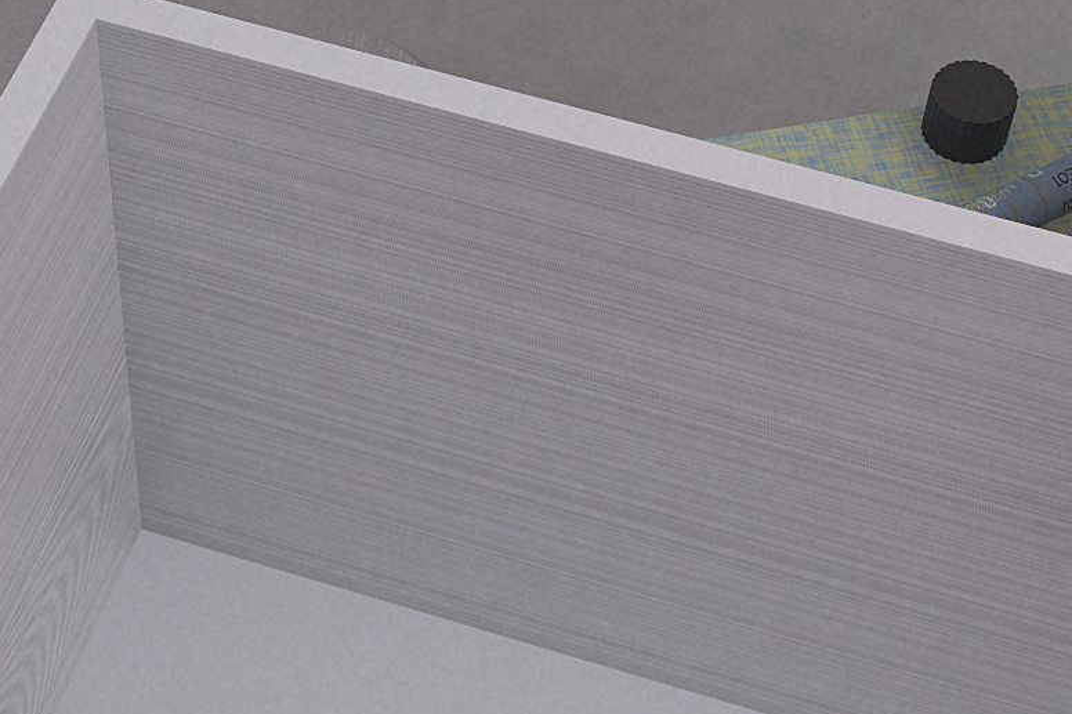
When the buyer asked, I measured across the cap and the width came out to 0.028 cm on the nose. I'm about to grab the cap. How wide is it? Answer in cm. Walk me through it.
0.028 cm can't be right, so I'll go by the picture.
Distance from the camera ≈ 93.3 cm
Edge pixels: (928, 102), (1011, 122)
Apparent size = sqrt((1011 - 928)^2 + (122 - 102)^2) = 85 px
Focal length ≈ 2830 px
True size = distance from the camera * apparent size / focal length = 93.3 * 85 / 2830 = 2.8 cm
